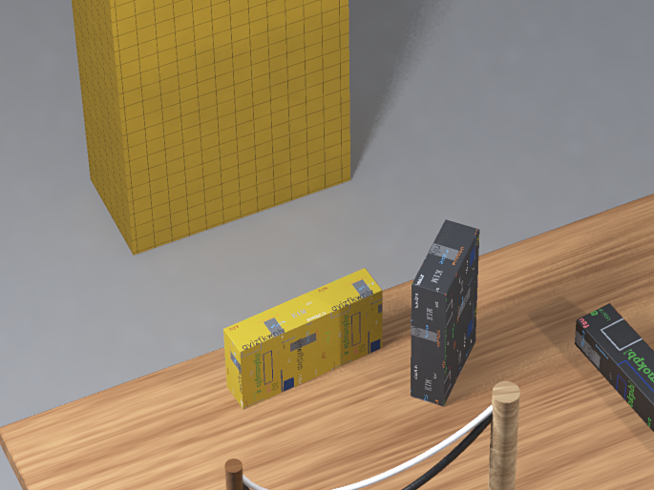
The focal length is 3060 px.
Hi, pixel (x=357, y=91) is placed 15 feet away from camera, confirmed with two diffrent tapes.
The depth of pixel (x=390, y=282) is 14.2 feet.
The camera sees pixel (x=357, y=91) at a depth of 15 feet.
